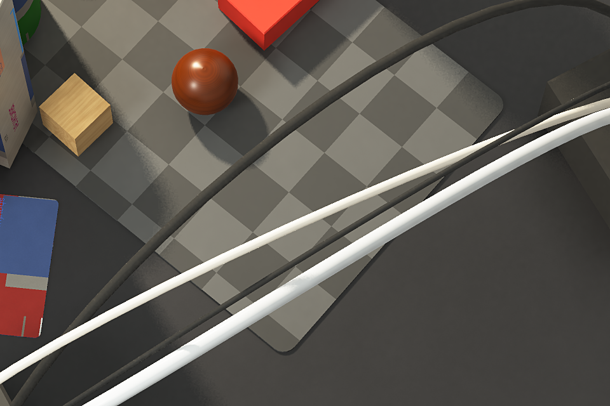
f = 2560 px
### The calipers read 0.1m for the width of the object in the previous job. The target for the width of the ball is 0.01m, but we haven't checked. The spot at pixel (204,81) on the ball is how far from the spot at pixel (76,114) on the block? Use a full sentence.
The direct distance between the spot at pixel (76,114) on the block and the spot at pixel (204,81) on the ball works out to 0.08m.

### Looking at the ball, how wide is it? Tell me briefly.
The physical width of the ball comes out to 0.04m.

